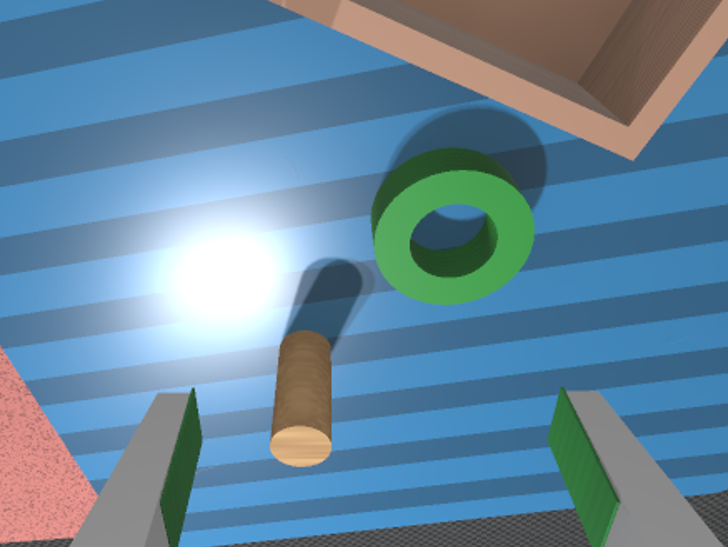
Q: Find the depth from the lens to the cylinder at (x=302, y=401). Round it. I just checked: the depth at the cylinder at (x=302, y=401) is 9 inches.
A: 9 inches
